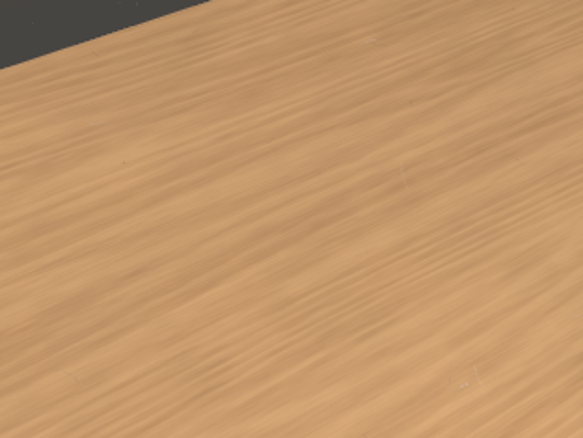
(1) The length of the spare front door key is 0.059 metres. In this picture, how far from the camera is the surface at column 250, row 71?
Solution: 0.482 metres.
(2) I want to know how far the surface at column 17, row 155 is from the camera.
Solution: 0.427 metres.
